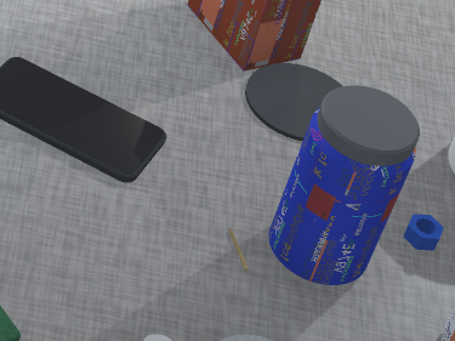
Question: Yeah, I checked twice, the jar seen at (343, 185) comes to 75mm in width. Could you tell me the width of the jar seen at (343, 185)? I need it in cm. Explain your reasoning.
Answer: Actual size ≈ 7.5 cm (your figure)
No estimate is needed, so the answer is 7.5 cm.
